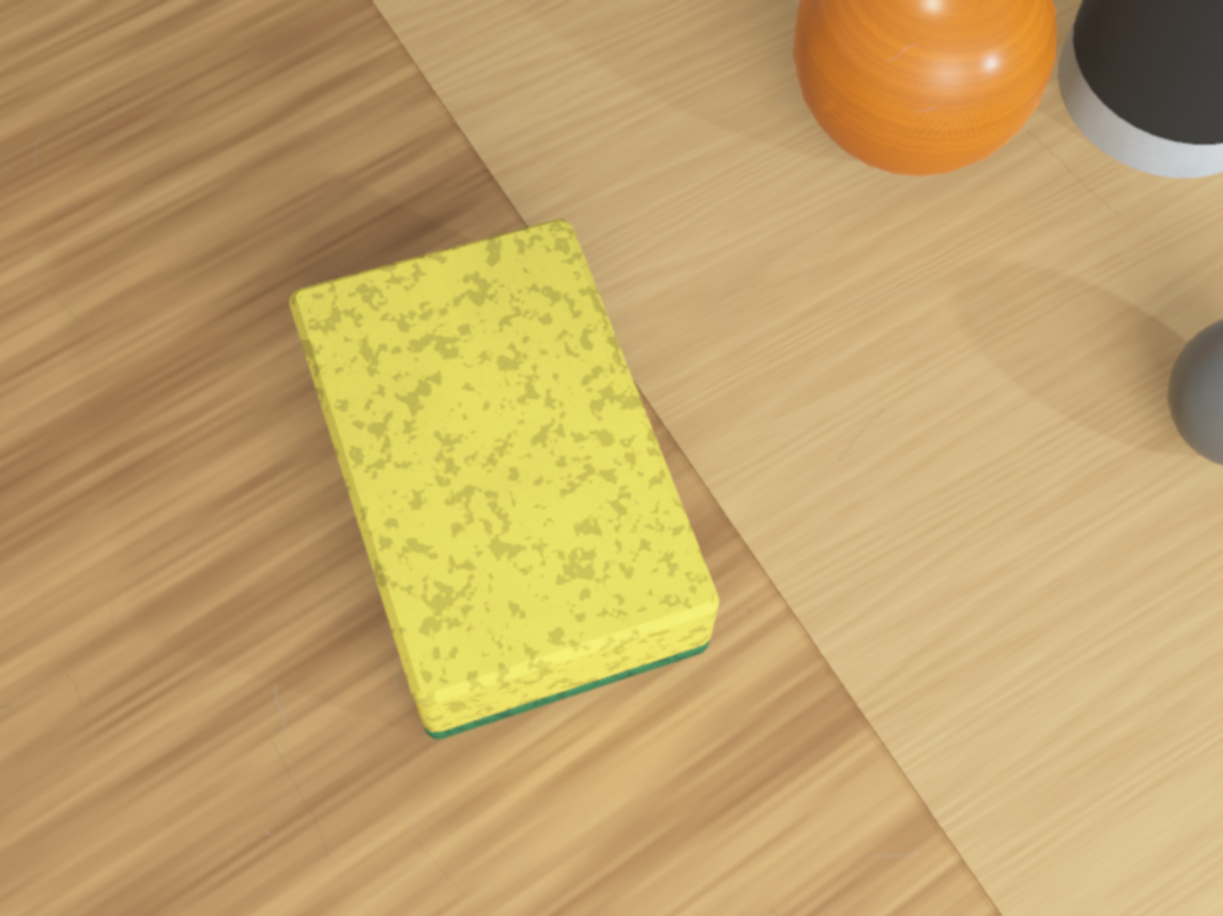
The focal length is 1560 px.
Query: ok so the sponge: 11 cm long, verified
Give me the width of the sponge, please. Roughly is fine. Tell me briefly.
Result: 7 cm
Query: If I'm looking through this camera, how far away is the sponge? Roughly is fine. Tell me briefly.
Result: 35 cm from the camera.
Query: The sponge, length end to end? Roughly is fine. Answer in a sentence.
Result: It's 11 cm.
